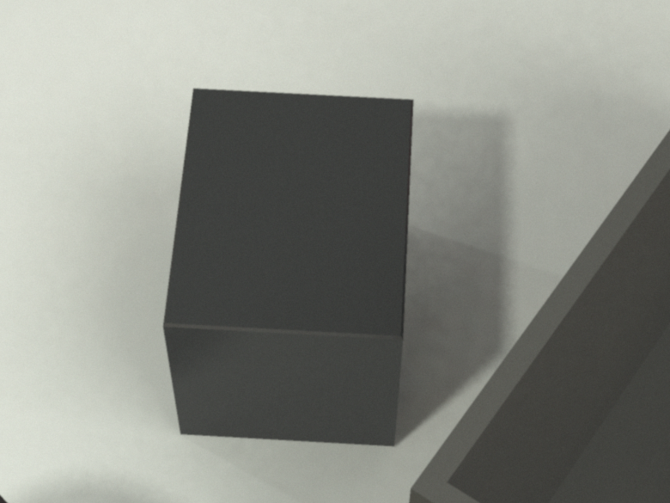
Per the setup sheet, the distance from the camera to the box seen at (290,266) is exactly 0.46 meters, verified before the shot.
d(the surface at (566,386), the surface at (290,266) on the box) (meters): 0.088
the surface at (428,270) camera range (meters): 0.537
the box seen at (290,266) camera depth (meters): 0.46
